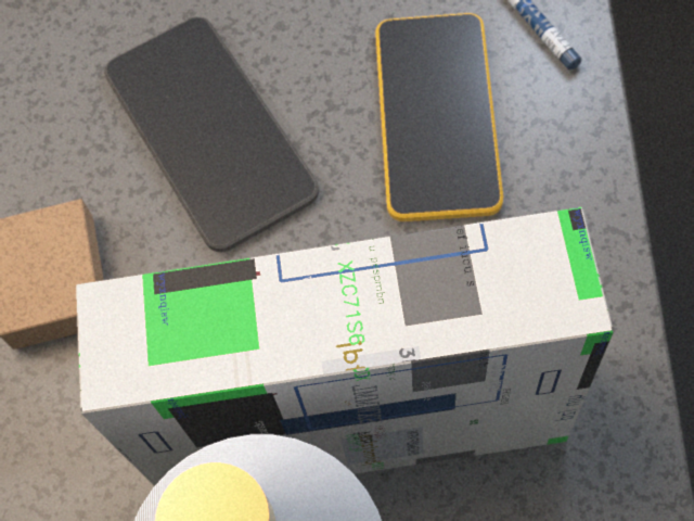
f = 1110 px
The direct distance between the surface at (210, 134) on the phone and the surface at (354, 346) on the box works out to 28 cm.
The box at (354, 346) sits 46 cm from the camera.
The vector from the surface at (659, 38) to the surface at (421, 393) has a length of 148 cm.
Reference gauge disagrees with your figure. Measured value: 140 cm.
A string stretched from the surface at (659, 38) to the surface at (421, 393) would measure 140 cm.
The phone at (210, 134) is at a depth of 65 cm.
